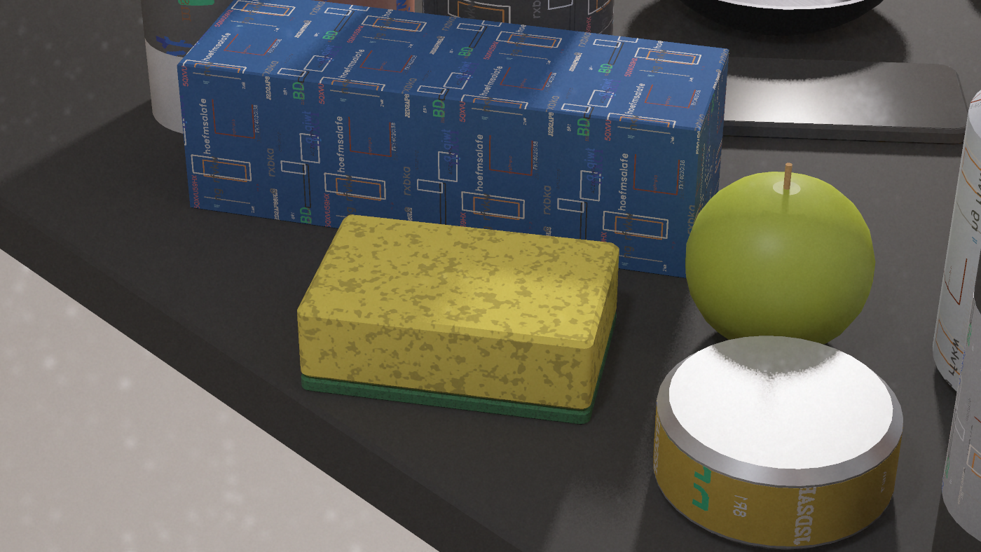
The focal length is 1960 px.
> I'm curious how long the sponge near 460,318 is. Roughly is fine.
0.12 m
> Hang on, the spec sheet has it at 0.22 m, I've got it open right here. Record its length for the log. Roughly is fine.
0.22 m
